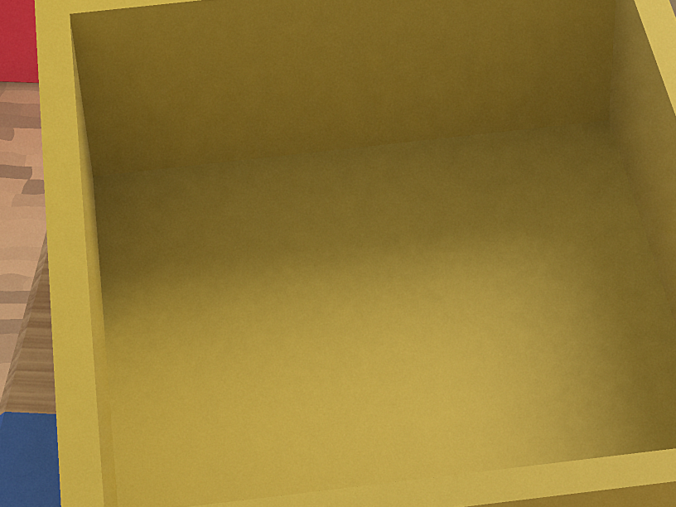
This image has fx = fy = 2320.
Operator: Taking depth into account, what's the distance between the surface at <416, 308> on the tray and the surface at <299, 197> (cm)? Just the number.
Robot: 4.1
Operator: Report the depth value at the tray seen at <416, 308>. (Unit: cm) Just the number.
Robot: 46.1
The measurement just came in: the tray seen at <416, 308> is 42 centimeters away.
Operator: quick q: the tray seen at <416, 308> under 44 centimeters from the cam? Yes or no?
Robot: yes
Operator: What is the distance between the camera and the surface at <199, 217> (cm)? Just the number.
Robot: 44
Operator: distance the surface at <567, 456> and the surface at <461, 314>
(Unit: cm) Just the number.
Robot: 3.8
